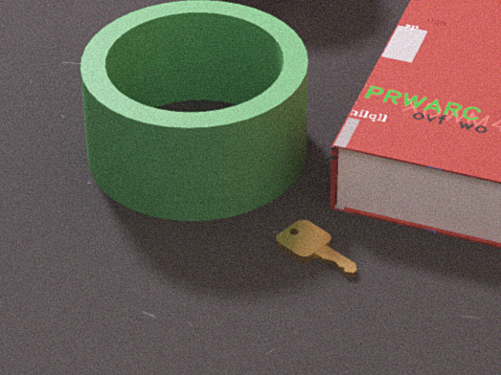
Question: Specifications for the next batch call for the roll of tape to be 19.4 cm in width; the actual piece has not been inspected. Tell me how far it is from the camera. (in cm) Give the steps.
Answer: True span ≈ 9.3 cm
Endpoints: (83, 110), (307, 110)
Apparent span = 307 - 83 = 224 px
Focal length ≈ 1480 px
Distance from the camera = focal length × true span / apparent span = 1480 × 9.3 / 224 = 61.4 cm
